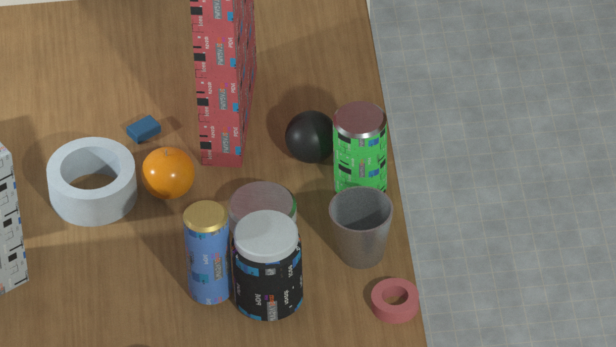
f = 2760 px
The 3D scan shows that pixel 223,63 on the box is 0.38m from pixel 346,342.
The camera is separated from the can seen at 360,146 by 3.4m.
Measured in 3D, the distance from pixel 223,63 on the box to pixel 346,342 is 0.38m.
